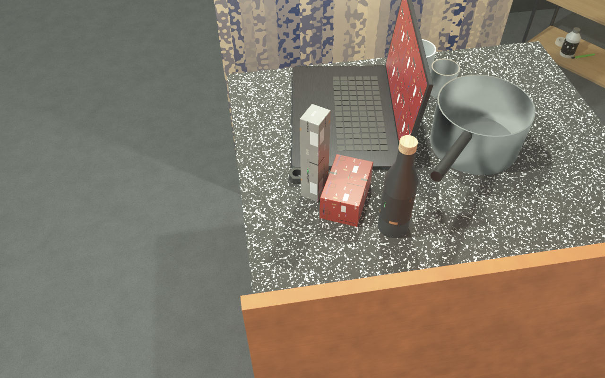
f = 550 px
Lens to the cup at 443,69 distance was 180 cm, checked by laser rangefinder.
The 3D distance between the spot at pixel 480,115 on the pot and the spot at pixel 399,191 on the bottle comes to 60.1 cm.
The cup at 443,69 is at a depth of 180 cm.
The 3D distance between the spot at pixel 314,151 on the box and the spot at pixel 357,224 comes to 23.5 cm.
